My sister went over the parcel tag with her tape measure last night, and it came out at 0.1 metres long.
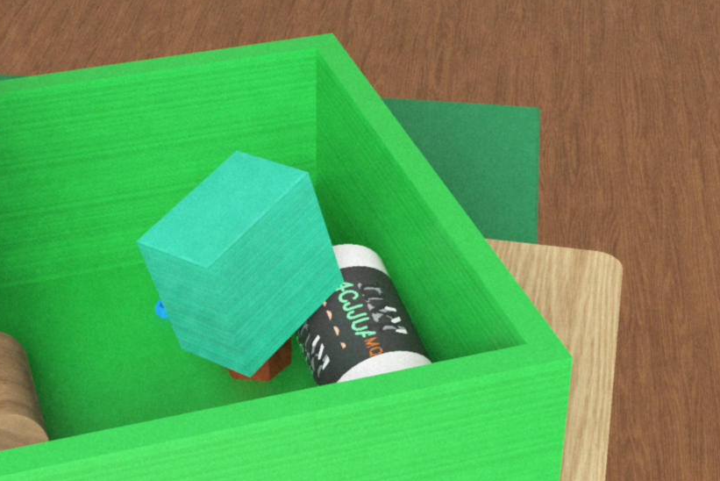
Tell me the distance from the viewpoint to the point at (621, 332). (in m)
2.254 metres

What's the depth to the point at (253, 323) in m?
0.71 metres

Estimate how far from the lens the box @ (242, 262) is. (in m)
0.694 metres

